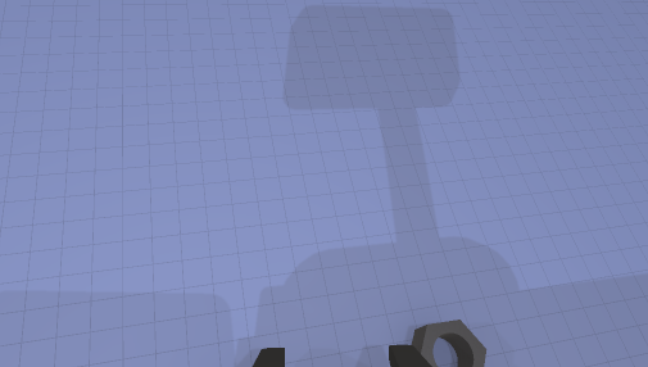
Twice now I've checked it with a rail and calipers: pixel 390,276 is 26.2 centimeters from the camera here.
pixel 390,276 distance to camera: 26.2 centimeters
